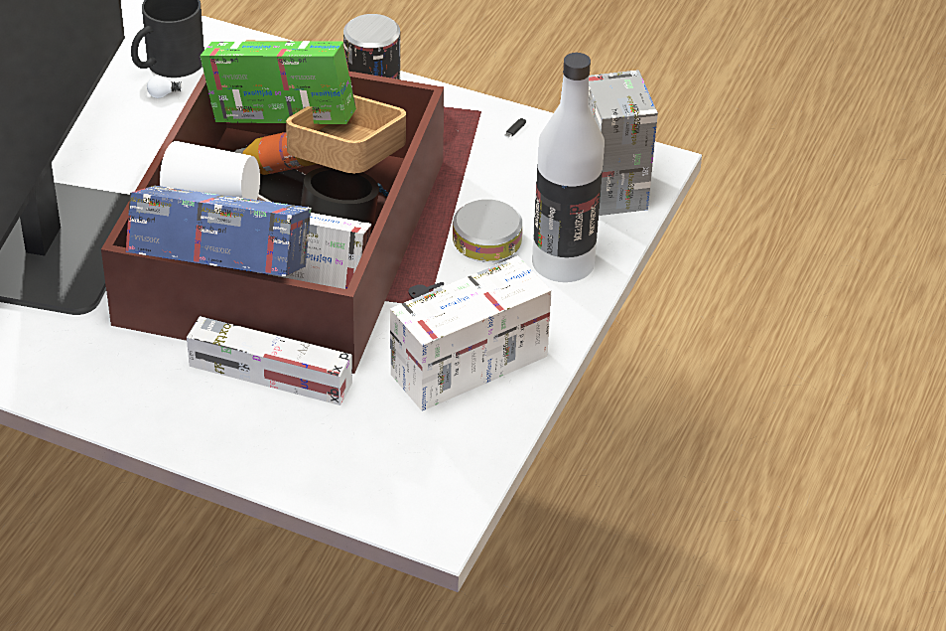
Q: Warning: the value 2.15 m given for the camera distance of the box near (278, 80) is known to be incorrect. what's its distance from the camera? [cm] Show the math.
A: Physical size ≈ 10.2 cm
Edges: (277, 42), (277, 122)
Apparent size = 122 − 42 = 80 px
Focal length ≈ 2080 px
Depth = focal length × physical size ÷ apparent size = 2080 × 10.2 ÷ 80 = 265.2 cm
